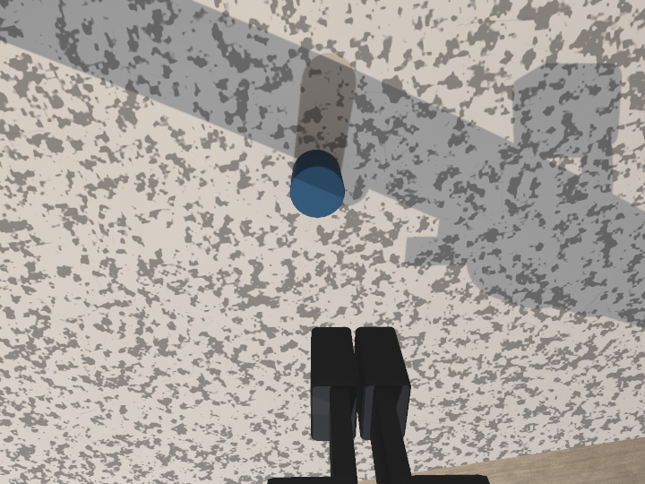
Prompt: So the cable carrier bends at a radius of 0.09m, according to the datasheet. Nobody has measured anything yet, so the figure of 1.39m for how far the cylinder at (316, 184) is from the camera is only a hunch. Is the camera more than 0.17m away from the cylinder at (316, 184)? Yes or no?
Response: Yes

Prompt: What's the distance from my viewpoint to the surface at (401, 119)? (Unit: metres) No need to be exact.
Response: 0.22m

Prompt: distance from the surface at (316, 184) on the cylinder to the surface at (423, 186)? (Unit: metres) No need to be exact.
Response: 0.07m

